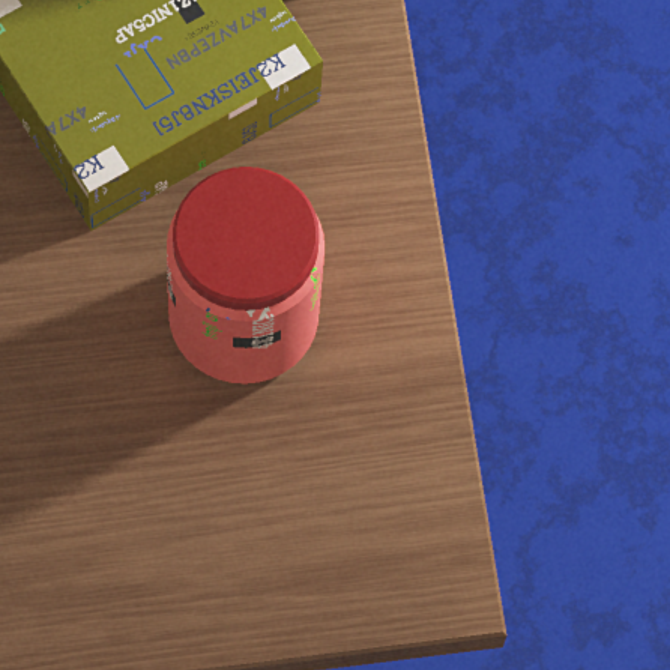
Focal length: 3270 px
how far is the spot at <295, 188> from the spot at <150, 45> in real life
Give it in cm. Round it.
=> approximately 16 cm
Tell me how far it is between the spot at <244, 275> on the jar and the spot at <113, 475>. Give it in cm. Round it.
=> approximately 16 cm
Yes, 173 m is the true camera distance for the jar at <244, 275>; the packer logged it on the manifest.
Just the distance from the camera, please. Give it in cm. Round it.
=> 173 m can't be right. It looks like about 173 cm.
